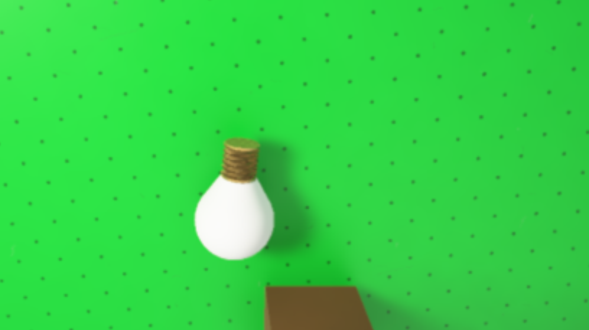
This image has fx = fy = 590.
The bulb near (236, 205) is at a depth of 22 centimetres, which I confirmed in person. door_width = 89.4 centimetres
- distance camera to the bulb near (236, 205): 22 centimetres
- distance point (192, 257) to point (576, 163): 16.5 centimetres
